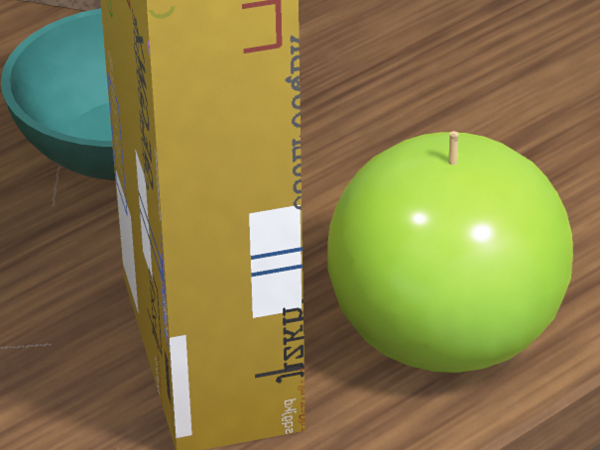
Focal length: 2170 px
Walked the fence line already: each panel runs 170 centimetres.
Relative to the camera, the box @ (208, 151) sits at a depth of 56 centimetres.
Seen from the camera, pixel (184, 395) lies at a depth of 61 centimetres.
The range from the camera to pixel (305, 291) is 68 centimetres.
